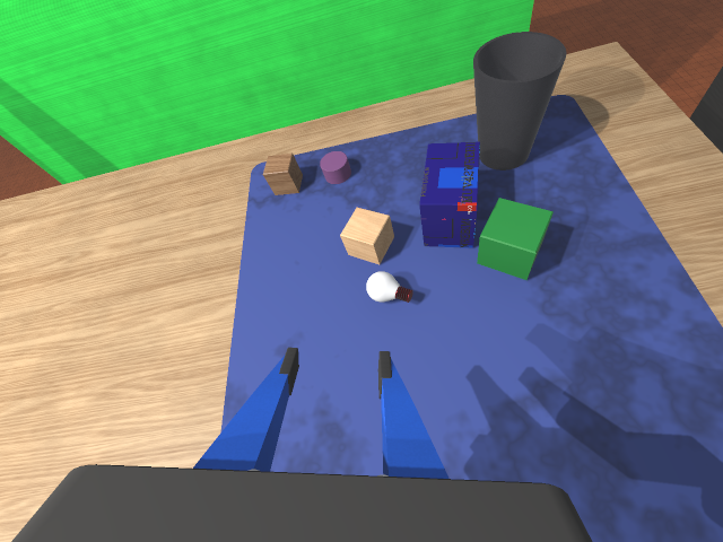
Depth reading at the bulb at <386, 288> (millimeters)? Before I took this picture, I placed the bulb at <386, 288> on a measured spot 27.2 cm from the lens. 272 mm.
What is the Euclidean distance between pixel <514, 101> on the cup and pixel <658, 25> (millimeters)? 1796 mm.
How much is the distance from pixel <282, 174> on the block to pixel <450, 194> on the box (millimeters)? 169 mm.
